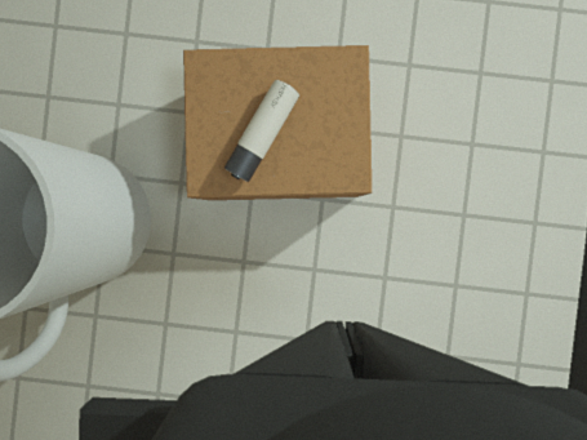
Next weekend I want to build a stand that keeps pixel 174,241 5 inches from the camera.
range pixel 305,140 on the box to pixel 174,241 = 4.6 inches
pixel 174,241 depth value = 11.2 inches
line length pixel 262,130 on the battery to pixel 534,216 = 7.4 inches
